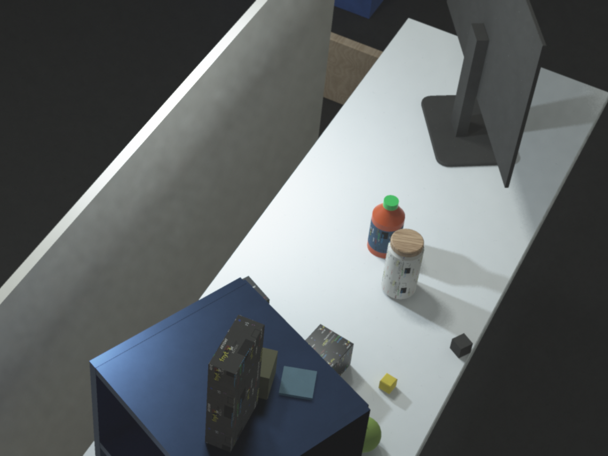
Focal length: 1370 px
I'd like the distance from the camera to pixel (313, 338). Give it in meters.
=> 2.5m
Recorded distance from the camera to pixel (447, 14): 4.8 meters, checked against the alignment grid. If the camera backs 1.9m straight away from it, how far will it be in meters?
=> 6.7m
